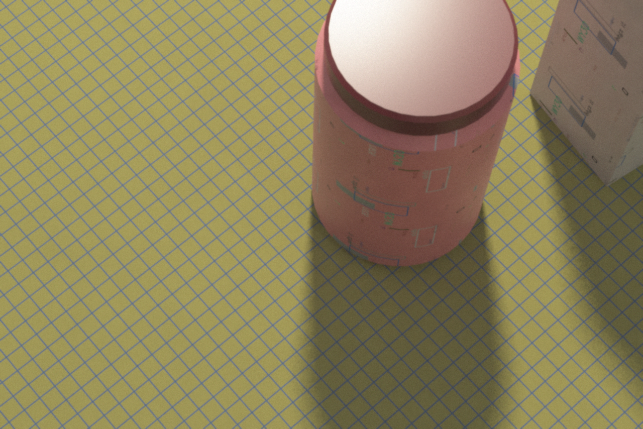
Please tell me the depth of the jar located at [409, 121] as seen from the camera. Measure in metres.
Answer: about 0.531 m
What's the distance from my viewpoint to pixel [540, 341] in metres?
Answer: about 0.65 m
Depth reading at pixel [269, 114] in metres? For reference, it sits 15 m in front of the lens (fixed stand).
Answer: Roughly 0.697 m. The 15 m figure must have the wrong number or unit.
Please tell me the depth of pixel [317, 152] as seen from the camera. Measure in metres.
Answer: about 0.613 m
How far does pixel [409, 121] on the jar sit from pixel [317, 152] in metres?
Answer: about 0.091 m
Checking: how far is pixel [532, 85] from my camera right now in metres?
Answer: about 0.697 m
